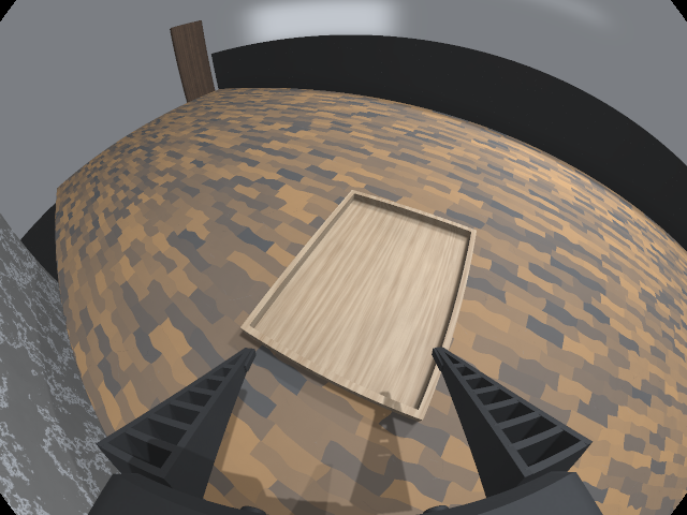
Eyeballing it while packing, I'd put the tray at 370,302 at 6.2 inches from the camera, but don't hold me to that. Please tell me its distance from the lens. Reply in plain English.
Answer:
Estimated at 8 inches.
